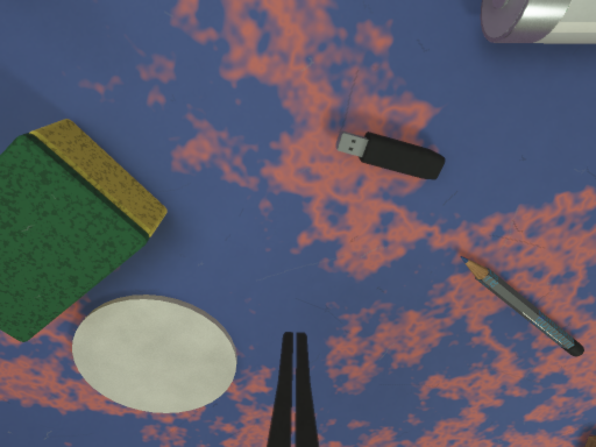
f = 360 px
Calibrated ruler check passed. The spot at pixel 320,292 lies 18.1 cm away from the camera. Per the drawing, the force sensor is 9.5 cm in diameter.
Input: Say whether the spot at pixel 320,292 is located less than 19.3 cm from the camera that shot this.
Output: Yes
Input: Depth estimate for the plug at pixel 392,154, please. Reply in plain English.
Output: 13.8 cm from the camera.
